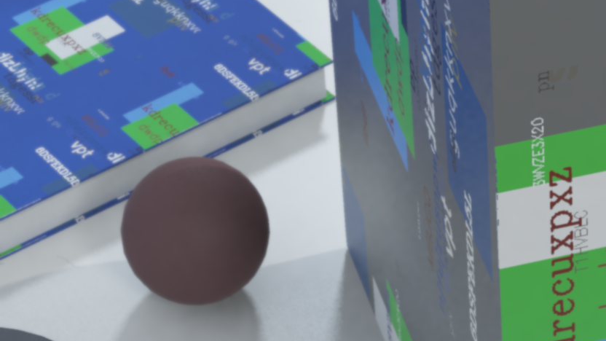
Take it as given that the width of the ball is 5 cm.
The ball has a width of 5 cm.
